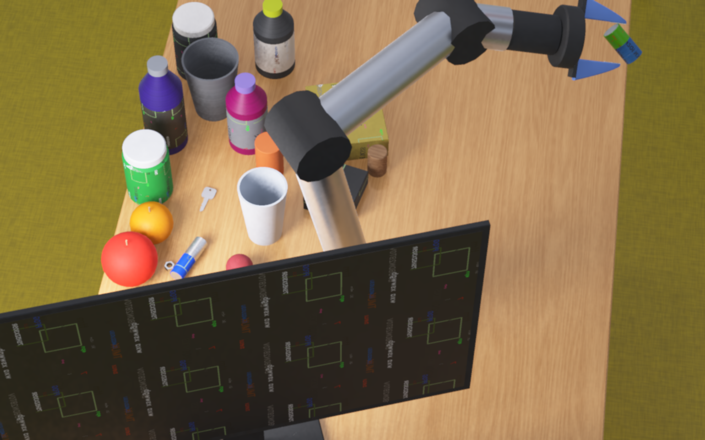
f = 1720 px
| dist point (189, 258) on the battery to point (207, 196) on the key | 0.13m. |
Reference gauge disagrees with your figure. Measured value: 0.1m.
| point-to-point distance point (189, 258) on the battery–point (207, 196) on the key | 0.1m. |
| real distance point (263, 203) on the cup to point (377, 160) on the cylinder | 0.15m. |
